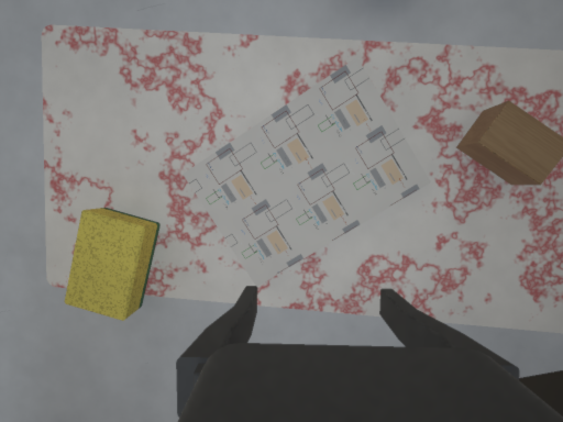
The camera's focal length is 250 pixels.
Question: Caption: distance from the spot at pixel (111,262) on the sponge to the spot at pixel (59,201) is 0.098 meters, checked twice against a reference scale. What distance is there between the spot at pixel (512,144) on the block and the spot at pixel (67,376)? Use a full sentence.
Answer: Measured in 3D, the distance from the spot at pixel (512,144) on the block to the spot at pixel (67,376) is 0.509 meters.

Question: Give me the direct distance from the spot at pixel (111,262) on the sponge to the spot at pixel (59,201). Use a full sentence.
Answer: In the real scene, the spot at pixel (111,262) on the sponge and the spot at pixel (59,201) are separated by 0.098 meters, point to point.

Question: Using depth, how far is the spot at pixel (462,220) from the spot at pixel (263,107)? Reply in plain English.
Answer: Straight-line distance, the spot at pixel (462,220) to the spot at pixel (263,107): 0.227 meters.

